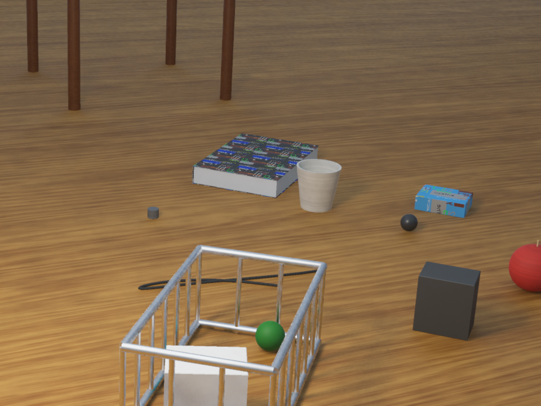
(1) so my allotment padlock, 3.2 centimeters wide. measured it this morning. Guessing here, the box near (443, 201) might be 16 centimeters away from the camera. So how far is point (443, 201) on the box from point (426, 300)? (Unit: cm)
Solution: 49
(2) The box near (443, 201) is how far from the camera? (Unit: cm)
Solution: 196
